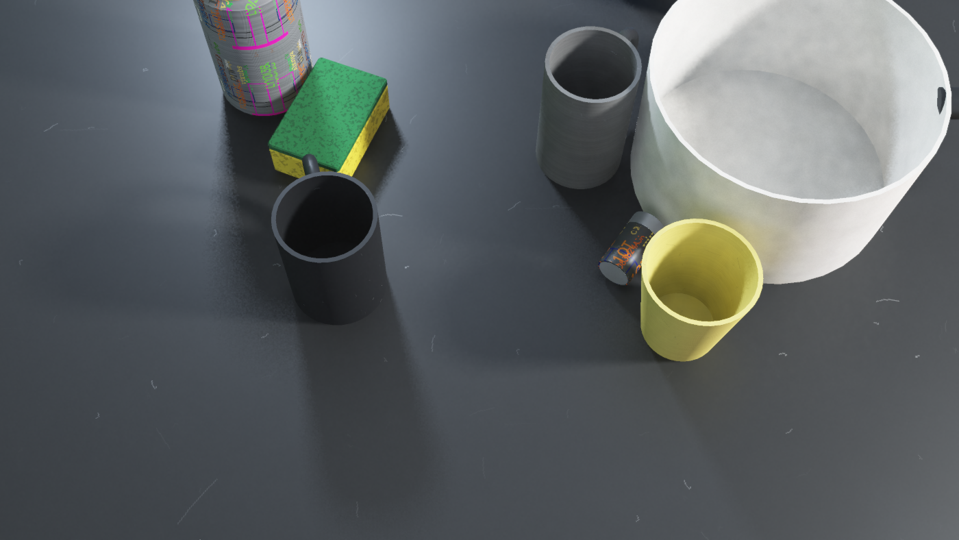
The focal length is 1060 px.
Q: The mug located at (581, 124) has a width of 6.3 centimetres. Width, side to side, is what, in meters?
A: 0.063 m.
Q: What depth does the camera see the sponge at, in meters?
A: 0.78 m.
